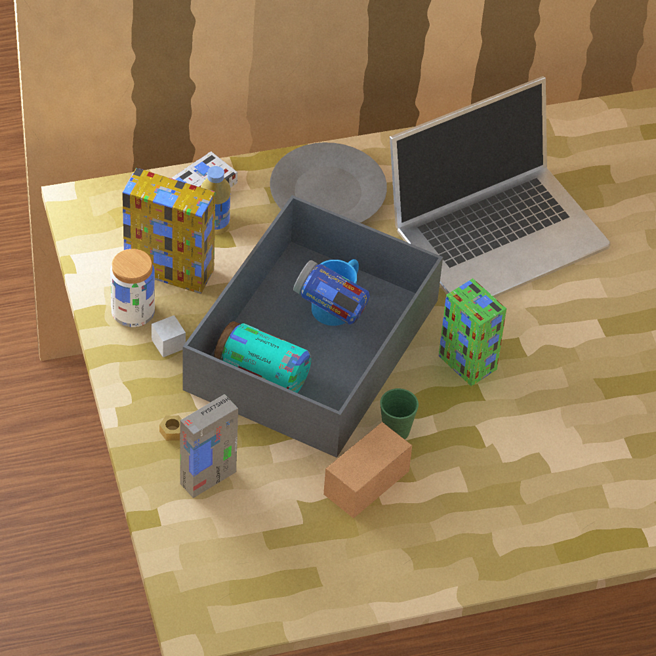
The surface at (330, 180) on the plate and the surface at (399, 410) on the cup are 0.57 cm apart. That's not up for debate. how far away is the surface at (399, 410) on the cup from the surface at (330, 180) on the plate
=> About 0.57m, going by the photo. Is 0.57 cm a typo?
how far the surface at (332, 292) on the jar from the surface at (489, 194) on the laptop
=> 0.49m
